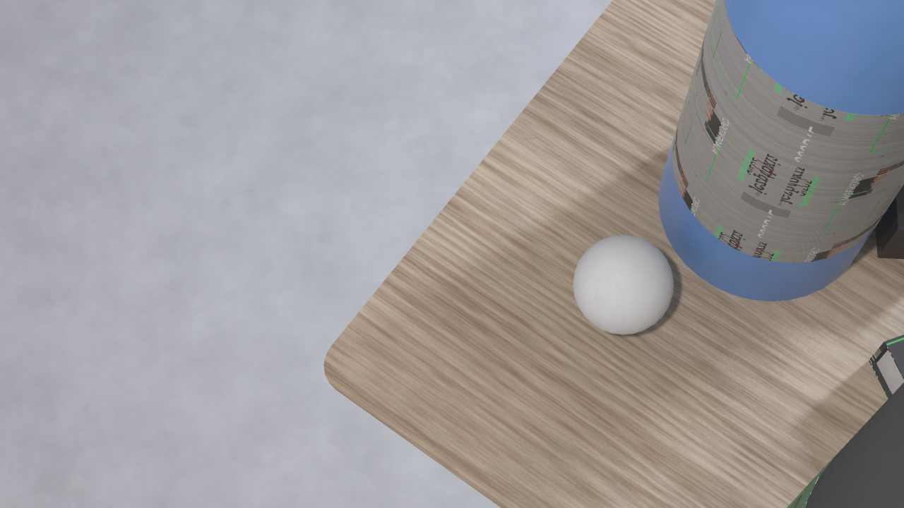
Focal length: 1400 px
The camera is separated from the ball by 53.6 cm.
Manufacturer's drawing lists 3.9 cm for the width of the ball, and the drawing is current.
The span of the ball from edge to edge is 3.9 cm.
